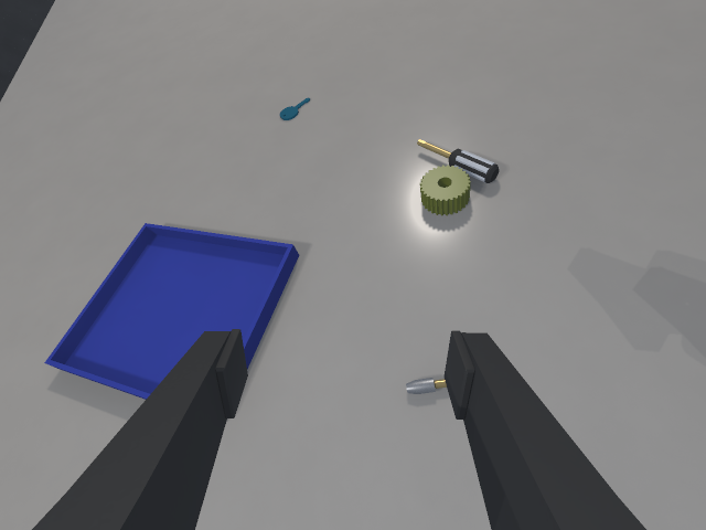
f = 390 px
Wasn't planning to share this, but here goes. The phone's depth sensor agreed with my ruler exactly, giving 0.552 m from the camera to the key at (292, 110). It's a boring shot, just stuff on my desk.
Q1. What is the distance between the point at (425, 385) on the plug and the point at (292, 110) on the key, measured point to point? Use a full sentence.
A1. Going straight from the point at (425, 385) on the plug to the point at (292, 110) on the key covers 0.423 m.

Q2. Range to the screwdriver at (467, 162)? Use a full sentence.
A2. The camera is separated from the screwdriver at (467, 162) by 0.403 m.

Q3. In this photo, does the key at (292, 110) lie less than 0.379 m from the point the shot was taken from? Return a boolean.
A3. false

